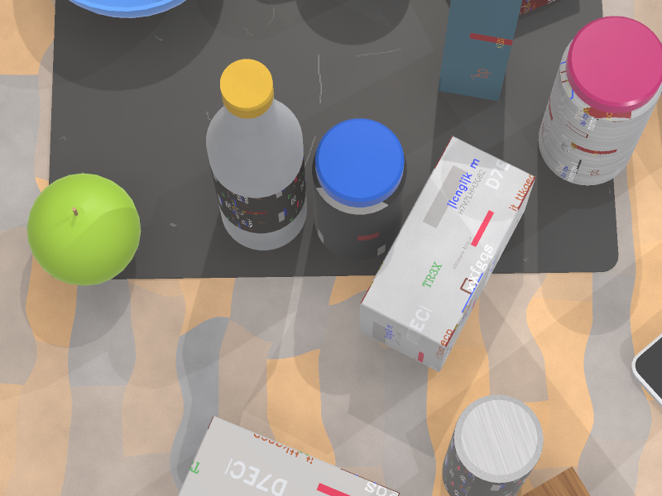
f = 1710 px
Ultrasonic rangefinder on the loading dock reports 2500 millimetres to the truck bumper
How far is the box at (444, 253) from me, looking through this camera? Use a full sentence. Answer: The z-distance from the camera to the box at (444, 253) is 1105 millimetres.
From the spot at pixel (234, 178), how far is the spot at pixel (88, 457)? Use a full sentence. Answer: Measured in 3D, the distance from the spot at pixel (234, 178) to the spot at pixel (88, 457) is 230 millimetres.
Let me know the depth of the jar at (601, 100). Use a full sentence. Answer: The camera sees the jar at (601, 100) at a depth of 1054 millimetres.
